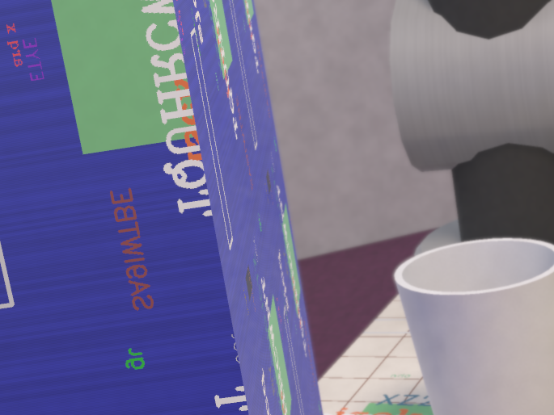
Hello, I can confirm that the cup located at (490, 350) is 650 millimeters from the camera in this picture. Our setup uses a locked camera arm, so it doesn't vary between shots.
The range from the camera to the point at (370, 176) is 4102 millimeters.
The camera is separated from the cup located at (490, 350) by 650 millimeters.
